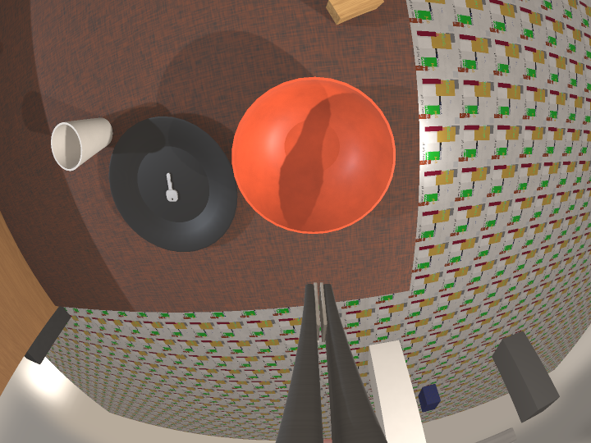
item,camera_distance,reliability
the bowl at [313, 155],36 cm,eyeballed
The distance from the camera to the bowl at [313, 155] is 38.2 cm.
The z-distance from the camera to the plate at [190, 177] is 40 cm.
